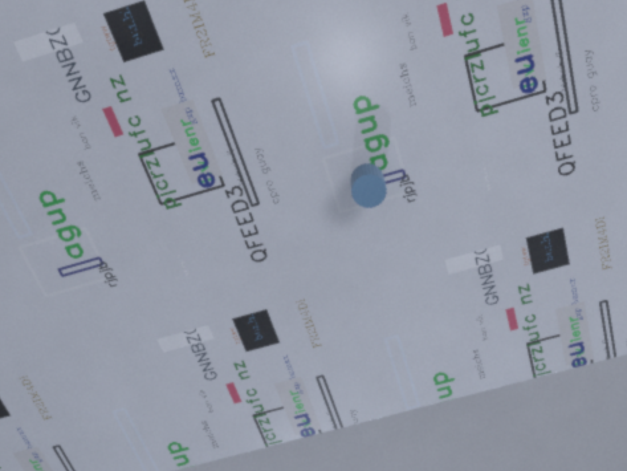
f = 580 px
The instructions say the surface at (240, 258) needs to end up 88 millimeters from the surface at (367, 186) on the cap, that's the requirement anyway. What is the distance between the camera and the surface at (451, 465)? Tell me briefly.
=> The surface at (451, 465) sits 1363 millimeters from the camera.
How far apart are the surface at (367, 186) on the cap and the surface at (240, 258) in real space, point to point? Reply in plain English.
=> Straight-line distance, the surface at (367, 186) on the cap to the surface at (240, 258): 110 millimeters.
